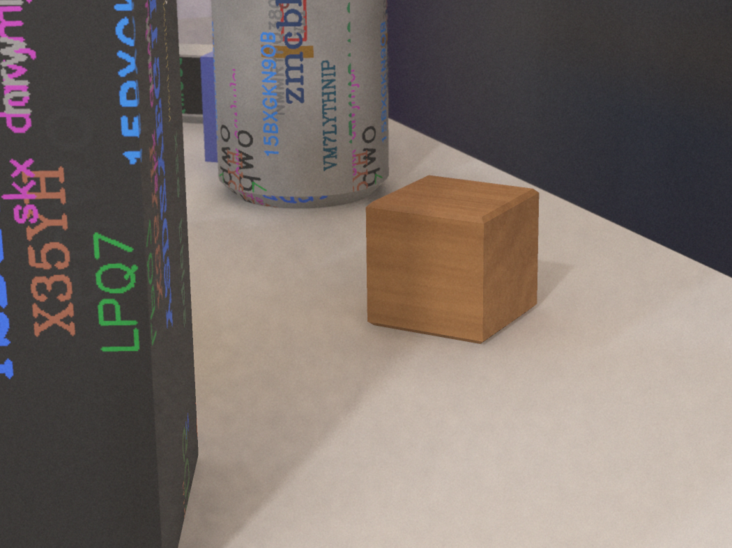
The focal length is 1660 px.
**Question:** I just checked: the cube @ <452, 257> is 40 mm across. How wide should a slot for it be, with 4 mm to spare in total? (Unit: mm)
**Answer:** 44 mm.

